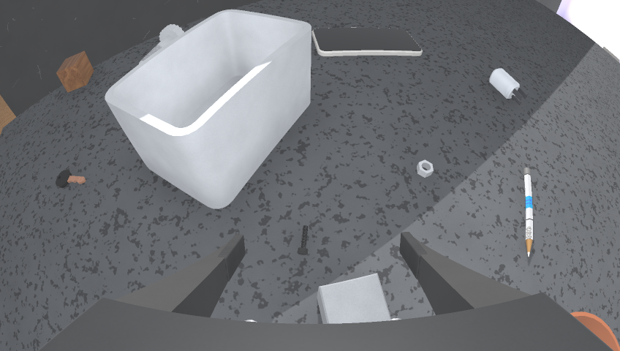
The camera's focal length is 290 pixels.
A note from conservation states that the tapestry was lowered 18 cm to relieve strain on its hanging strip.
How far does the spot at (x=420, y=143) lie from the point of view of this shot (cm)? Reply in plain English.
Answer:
Seen from the camera, the spot at (x=420, y=143) lies at a depth of 25.5 cm.
